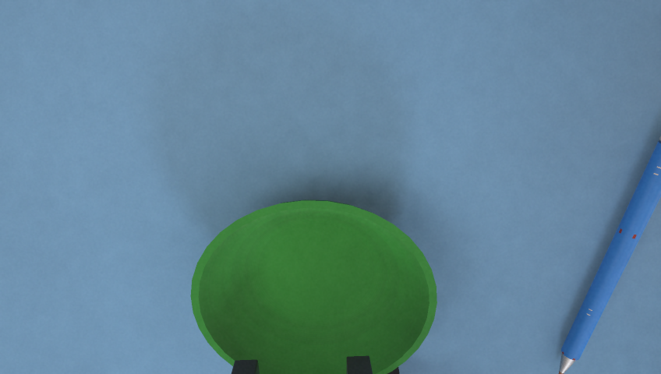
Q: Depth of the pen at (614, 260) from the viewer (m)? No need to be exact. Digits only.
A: 0.18
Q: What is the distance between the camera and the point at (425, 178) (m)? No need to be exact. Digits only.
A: 0.18
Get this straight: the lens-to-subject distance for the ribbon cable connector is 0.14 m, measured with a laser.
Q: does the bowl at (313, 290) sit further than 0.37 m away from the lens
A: no
